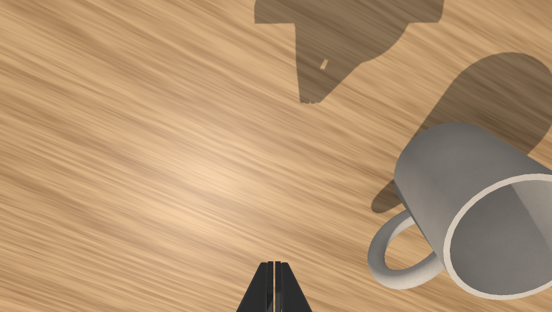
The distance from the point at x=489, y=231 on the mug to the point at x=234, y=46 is 18.7 cm.
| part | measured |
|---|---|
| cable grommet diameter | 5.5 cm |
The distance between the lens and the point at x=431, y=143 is 22.3 cm.
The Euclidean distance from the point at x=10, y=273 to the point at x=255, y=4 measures 25.2 cm.
